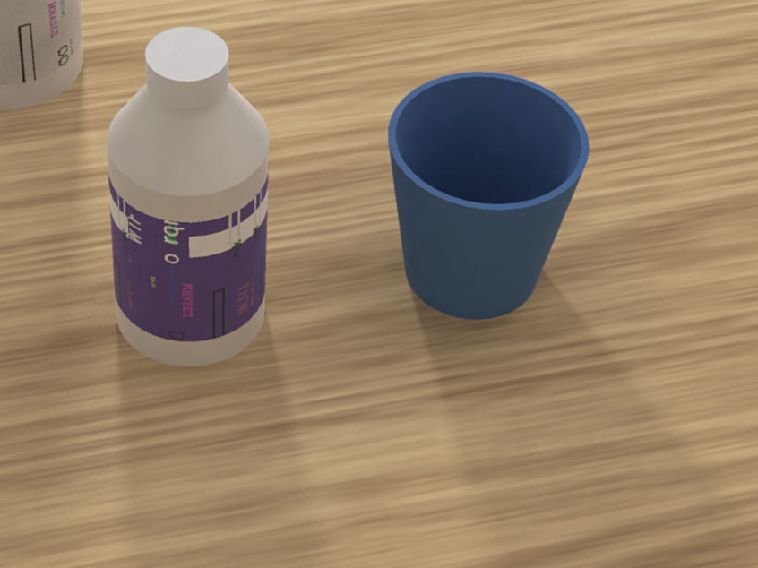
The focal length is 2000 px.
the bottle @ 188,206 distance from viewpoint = 73.2cm
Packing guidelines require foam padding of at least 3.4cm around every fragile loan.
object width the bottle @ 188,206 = 5.9cm
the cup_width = 7.2cm
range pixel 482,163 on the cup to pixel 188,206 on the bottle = 15.7cm
